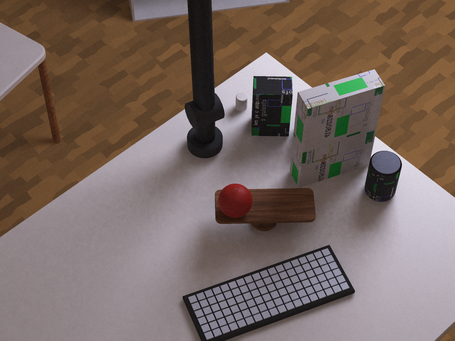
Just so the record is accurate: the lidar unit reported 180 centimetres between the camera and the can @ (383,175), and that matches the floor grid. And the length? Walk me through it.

Distance from the camera ≈ 180.0 cm (your figure)
Edges: (376, 201), (388, 151)
Span in the image = √((388 - 376)² + (201 - 151)²) = 51 px
Focal length ≈ 1020 px
Real span = distance from the camera · span in the image / focal length = 180.0 · 51 / 1020 = 9.0 cm
